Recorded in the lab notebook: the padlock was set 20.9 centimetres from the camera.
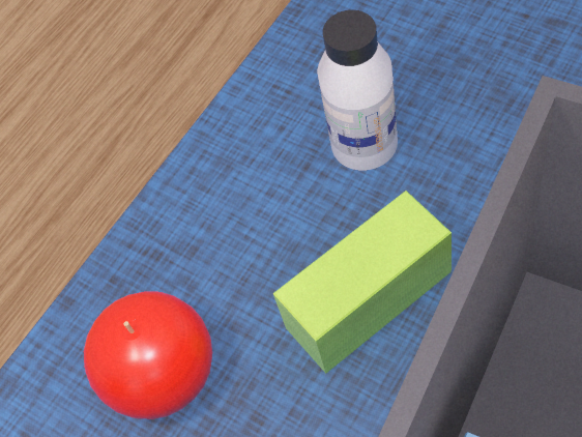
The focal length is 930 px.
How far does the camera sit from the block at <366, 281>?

50.2 centimetres

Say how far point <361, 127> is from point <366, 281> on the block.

10.4 centimetres

